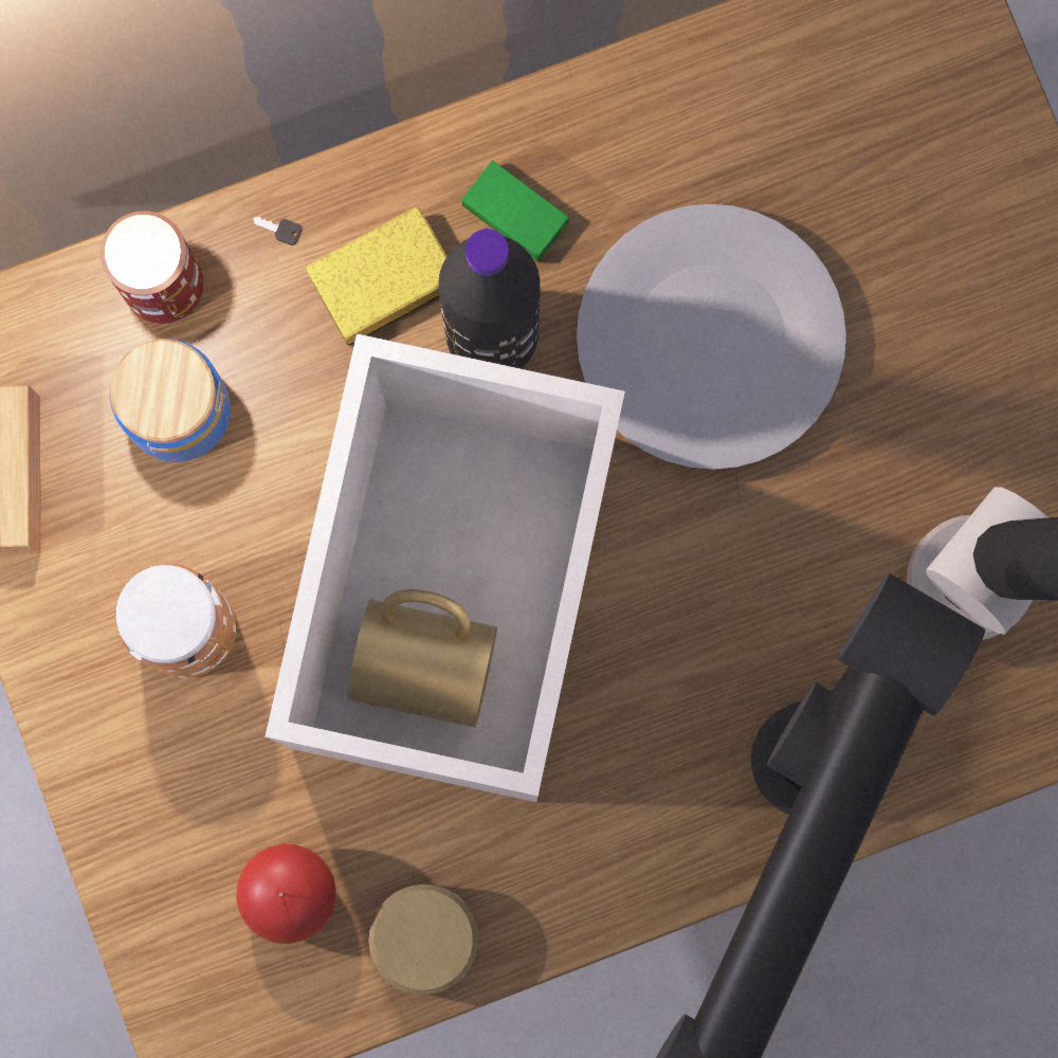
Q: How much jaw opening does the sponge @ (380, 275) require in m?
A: 0.07
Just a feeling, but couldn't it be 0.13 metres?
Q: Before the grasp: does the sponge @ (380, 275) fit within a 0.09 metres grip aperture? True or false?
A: True.
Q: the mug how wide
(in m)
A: 0.1
